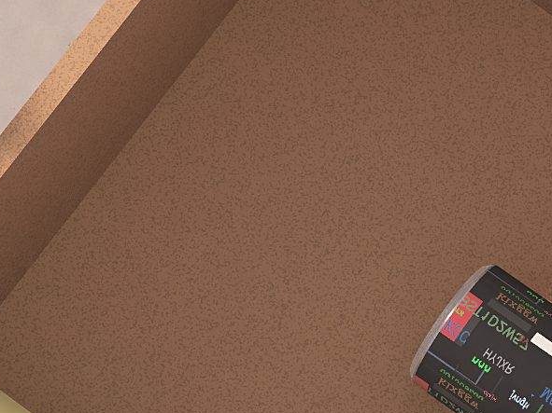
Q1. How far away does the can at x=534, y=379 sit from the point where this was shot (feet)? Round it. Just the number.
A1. 5

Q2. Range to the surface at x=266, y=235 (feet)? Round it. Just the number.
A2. 6

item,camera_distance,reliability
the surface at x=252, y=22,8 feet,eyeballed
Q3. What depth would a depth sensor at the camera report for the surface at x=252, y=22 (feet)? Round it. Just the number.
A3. 6

